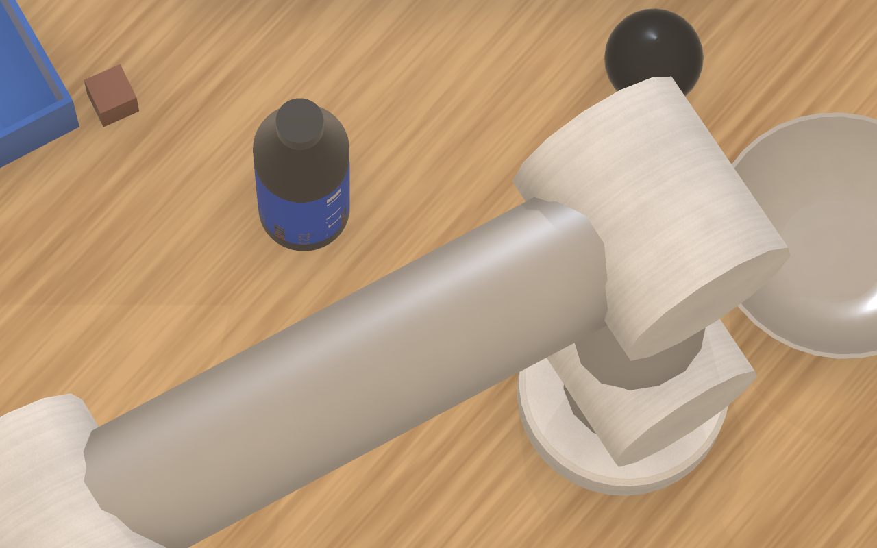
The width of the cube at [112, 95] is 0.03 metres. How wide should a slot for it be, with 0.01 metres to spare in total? 0.04 metres.
